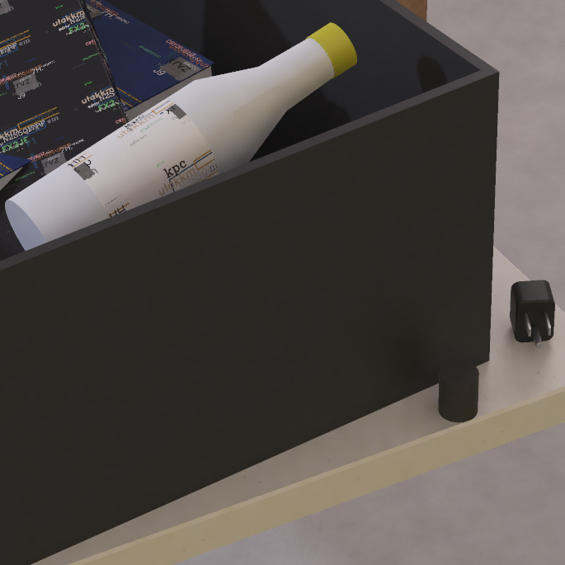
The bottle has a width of 0.05m.
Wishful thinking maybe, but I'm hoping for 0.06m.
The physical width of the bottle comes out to 0.05m.
